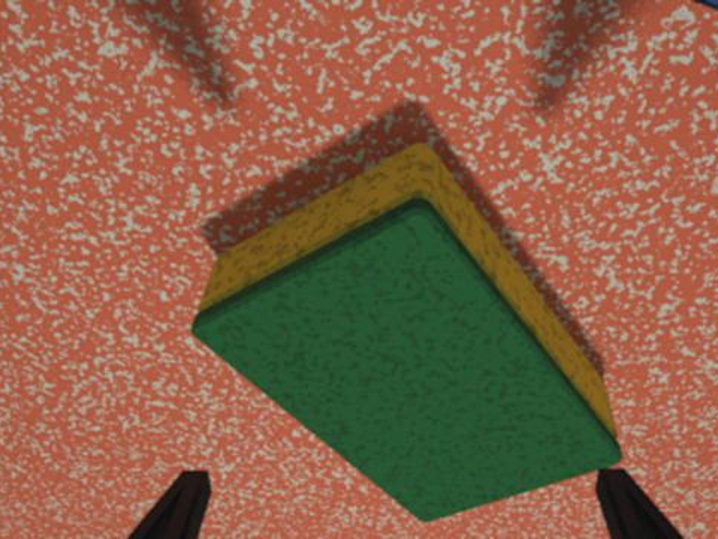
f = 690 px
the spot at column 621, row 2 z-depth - 138 mm
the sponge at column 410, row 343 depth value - 167 mm
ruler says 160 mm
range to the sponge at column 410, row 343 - 160 mm
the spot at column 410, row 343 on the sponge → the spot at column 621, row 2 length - 84 mm
